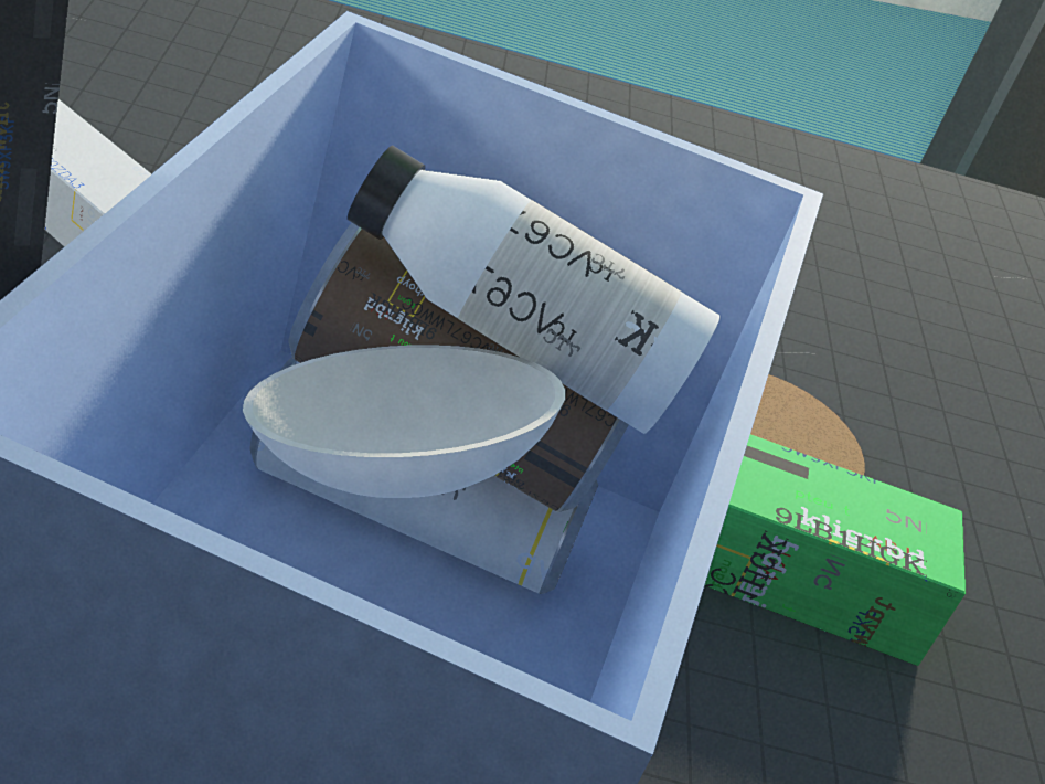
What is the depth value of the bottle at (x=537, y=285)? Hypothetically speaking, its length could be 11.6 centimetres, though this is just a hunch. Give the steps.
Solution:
True size: about 12.4 cm
Endpoints: (365, 180), (687, 378)
Size in pixels = sqrt((687 - 365)^2 + (378 - 180)^2) = 378 px
Focal length: about 1500 px
Depth = focal length * true size / size in pixels = 1500 * 12.4 / 378 = 49.2 cm
